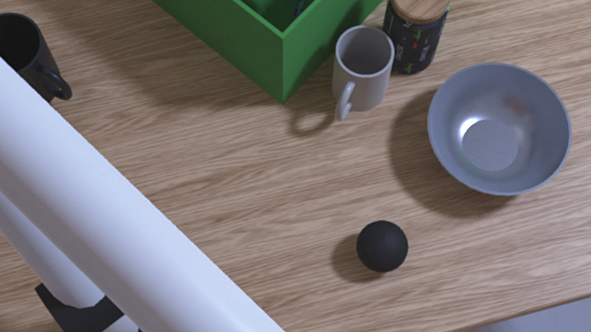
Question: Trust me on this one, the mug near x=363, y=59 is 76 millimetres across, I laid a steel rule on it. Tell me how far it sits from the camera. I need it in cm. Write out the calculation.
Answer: Actual size ≈ 7.6 cm (as stated)
Edges: (334, 71), (388, 77)
Size in the image = √((388 − 334)² + (77 − 71)²) = 54 px
Focal length ≈ 980 px
Distance = focal length × actual size ÷ size in the image = 980 × 7.6 ÷ 54 = 137.9 cm
